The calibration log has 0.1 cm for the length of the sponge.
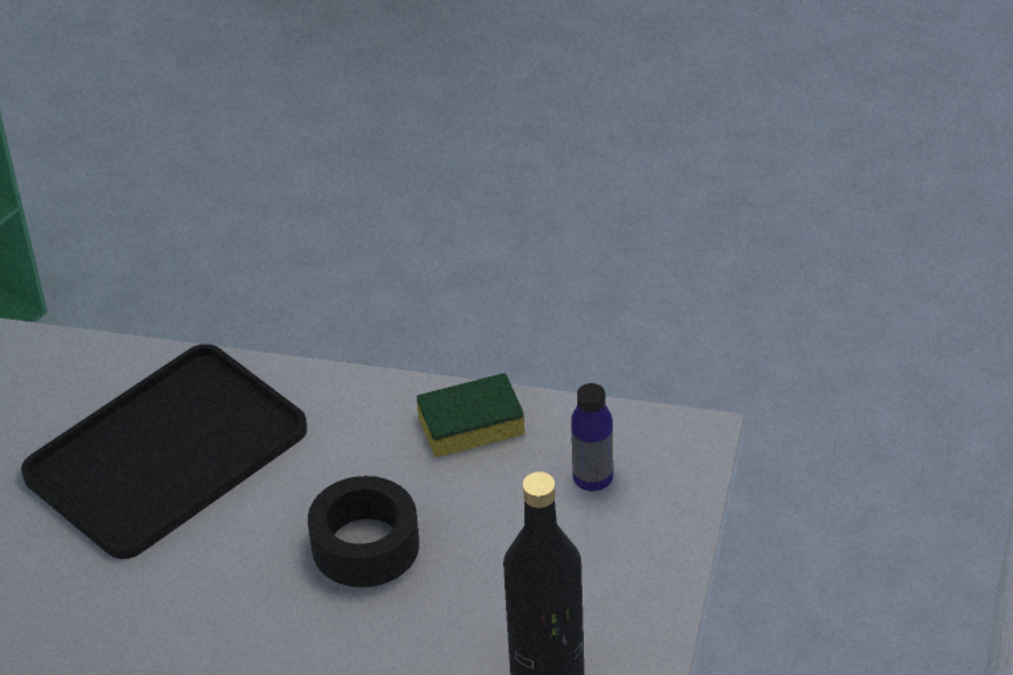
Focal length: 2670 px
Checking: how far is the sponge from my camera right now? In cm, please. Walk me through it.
0.1 cm can't be right, so I'll go by the picture.
True span ≈ 11.0 cm
Edges: (422, 427), (518, 402)
Span in pixels = sqrt((518 - 422)^2 + (427 - 402)^2) = 99 px
Depth = focal length * true span / span in pixels = 2670 * 11.0 / 99 = 296.7 cm
